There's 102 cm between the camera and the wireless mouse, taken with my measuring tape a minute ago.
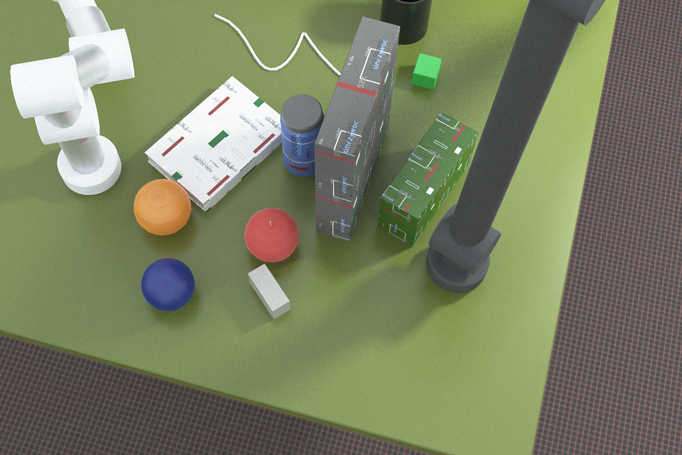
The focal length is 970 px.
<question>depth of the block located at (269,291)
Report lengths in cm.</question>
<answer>137 cm</answer>
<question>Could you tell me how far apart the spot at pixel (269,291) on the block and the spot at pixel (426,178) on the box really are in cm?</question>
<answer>27 cm</answer>
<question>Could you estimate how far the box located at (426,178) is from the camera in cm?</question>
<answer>138 cm</answer>
